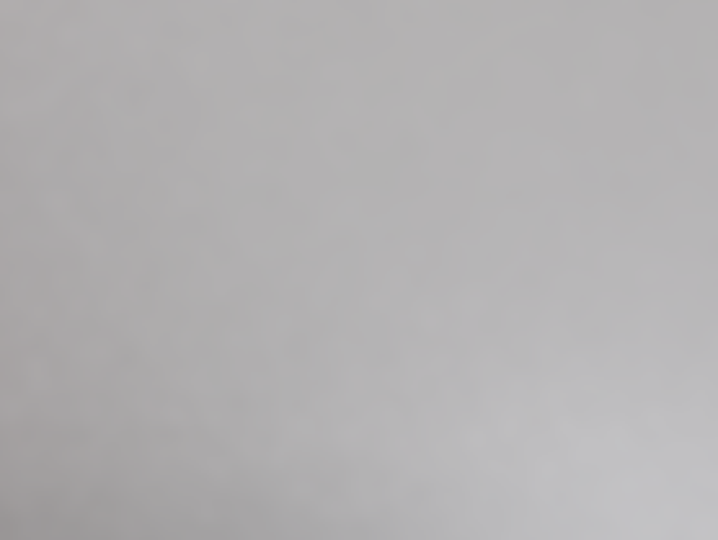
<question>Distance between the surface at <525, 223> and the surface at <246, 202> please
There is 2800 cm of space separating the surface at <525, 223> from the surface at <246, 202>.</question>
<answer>That 2800 cm doesn't fit this picture. I'd estimate 21.4 cm.</answer>
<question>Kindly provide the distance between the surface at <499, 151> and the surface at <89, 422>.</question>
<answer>It's about 38.2 cm.</answer>
